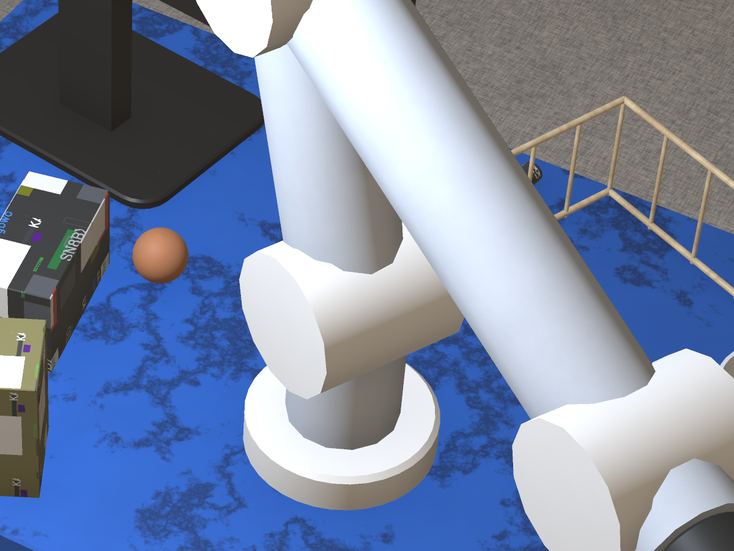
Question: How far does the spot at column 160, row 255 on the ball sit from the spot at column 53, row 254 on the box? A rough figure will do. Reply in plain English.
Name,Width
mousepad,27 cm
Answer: Approximately 10 cm.

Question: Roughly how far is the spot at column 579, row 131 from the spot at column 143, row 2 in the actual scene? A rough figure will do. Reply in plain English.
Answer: Somewhere around 136 cm.

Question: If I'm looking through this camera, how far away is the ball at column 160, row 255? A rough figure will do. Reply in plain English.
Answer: About 206 cm from the camera.

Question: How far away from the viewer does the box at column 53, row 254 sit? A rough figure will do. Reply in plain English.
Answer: The depth is 200 cm.

